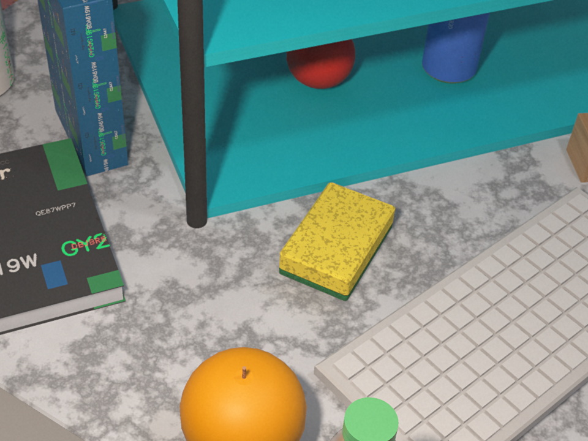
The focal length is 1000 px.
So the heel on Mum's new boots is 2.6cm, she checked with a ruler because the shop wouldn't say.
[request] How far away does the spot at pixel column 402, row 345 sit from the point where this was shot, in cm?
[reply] Approx. 72.9cm
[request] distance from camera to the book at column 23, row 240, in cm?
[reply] Approx. 77.8cm
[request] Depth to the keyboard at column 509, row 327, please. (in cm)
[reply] Approx. 74.6cm
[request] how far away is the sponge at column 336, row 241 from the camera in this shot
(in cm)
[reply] Approx. 78.6cm
